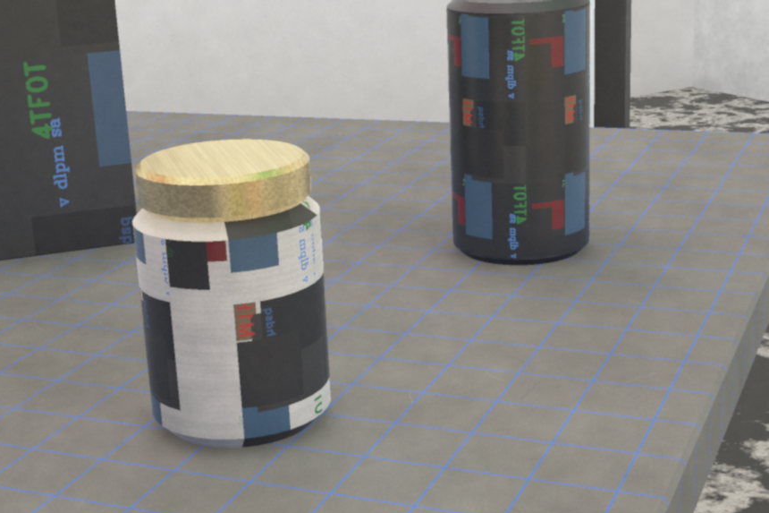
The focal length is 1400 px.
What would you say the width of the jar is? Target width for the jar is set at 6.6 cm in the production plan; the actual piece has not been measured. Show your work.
Depth ≈ 47.9 cm
Opposite edges: (141, 301), (323, 286)
Size in pixels = sqrt((323 - 141)^2 + (301 - 286)^2) = 183 px
Physical size = depth * size in pixels / focal length = 47.9 * 183 / 1400 = 6.3 cm
